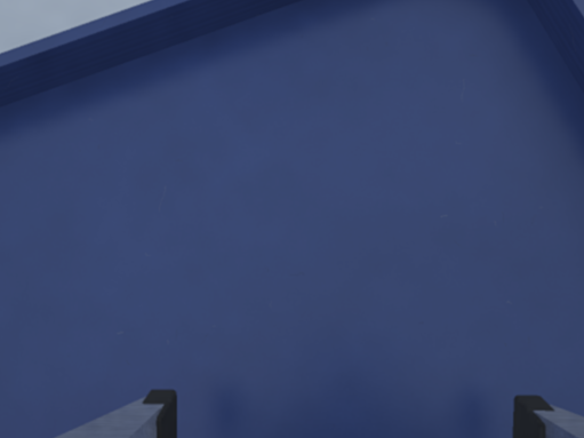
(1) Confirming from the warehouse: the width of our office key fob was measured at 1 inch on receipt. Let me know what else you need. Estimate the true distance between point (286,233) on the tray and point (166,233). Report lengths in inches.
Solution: 1.6
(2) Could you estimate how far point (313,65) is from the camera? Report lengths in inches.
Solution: 7.4
